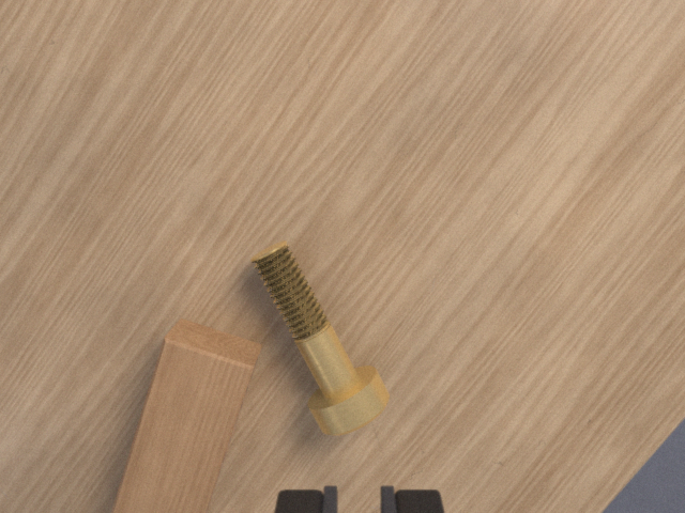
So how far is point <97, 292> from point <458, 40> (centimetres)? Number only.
17.4
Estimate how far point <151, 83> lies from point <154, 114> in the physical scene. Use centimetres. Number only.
1.2
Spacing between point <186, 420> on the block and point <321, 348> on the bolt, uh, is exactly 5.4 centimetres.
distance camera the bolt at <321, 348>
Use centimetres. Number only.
24.3
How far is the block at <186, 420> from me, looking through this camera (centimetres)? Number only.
24.4
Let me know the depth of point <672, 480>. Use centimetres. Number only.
105.2
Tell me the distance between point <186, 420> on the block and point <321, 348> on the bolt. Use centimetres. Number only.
5.4
